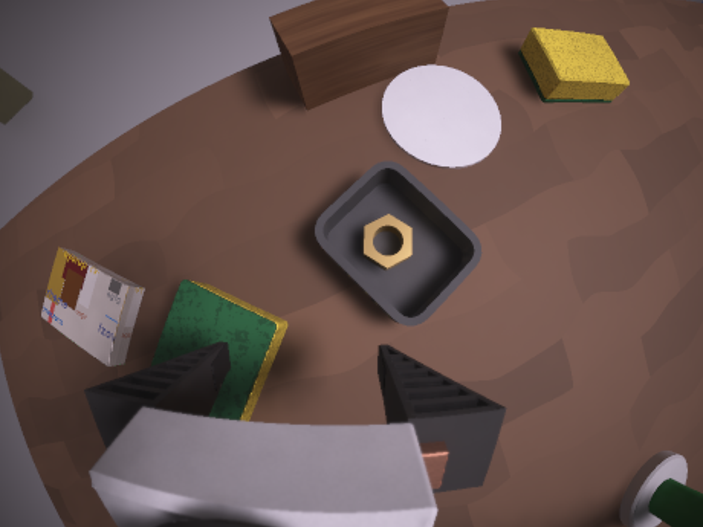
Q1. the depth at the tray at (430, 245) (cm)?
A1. 24.3 cm.

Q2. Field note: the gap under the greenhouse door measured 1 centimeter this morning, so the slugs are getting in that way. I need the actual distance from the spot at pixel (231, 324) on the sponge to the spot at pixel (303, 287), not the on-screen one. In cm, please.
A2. 6.1 cm.

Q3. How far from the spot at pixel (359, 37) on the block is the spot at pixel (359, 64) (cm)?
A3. 3.1 cm.

